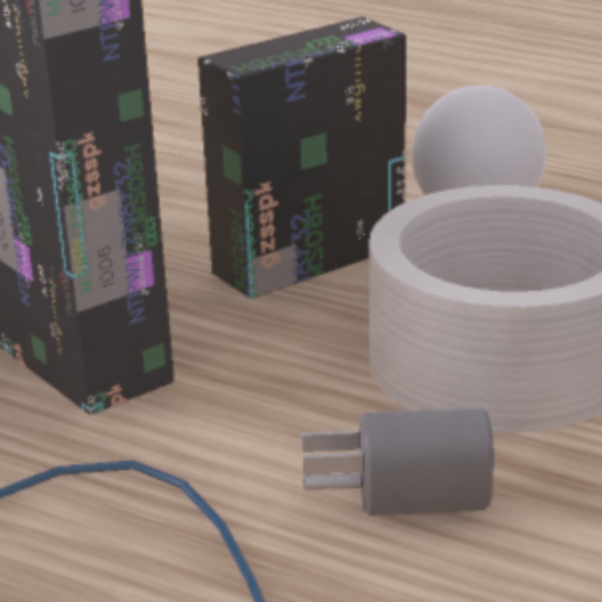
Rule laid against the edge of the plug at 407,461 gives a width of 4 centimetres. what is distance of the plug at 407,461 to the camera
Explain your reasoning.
Real span ≈ 4.0 cm, as given
Opposite edges: (395, 411), (401, 512)
Span in pixels = √((401 - 395)² + (512 - 411)²) = 101 px
Focal length ≈ 1570 px
Depth = focal length × real span / span in pixels = 1570 × 4.0 / 101 = 62.2 cm
